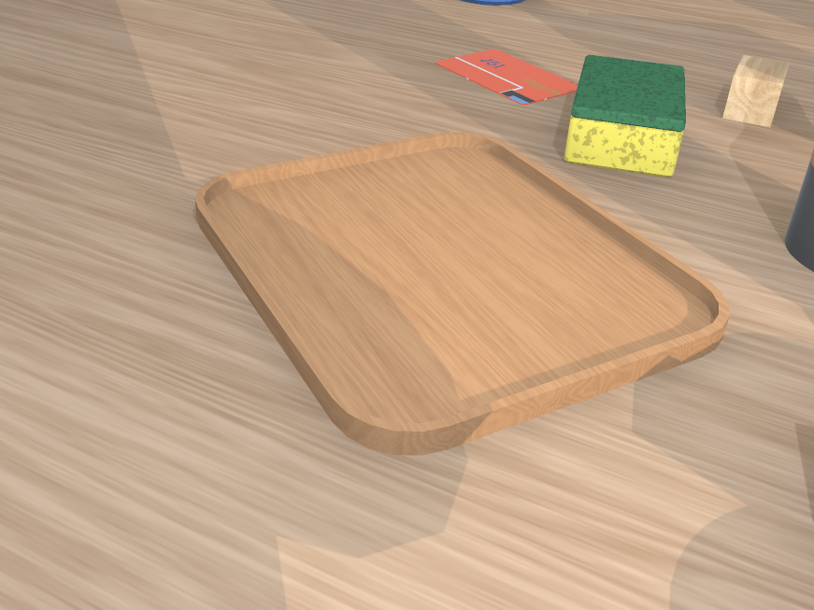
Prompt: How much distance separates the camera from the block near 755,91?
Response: 500 millimetres.

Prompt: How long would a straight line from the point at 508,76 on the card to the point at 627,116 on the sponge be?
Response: 142 millimetres.

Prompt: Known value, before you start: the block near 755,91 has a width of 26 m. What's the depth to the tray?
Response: 348 millimetres.

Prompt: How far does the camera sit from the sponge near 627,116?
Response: 433 millimetres.

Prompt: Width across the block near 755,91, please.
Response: That 26 m doesn't fit this picture. I'd estimate 26 millimetres.

